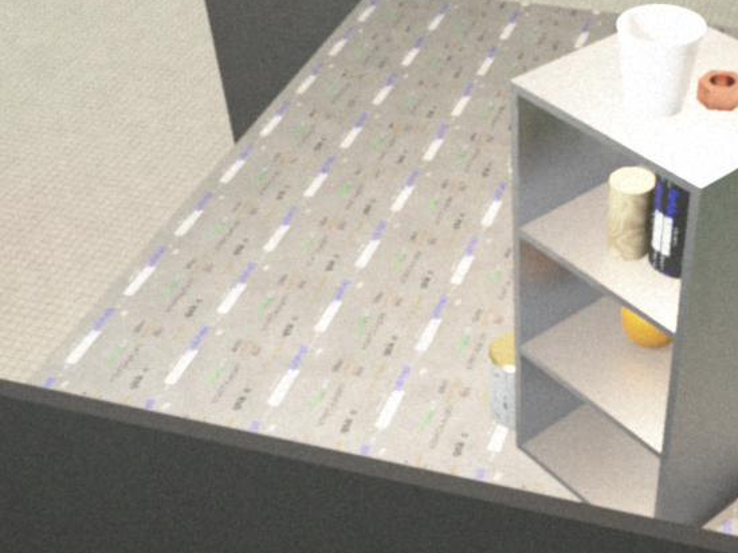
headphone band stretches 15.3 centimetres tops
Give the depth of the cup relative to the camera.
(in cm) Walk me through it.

Physical size: about 6.4 cm
Edges: (621, 62), (695, 62)
Apparent size = 695 - 621 = 74 px
Focal length: about 1120 px
Depth = focal length * physical size / apparent size = 1120 * 6.4 / 74 = 96.9 cm
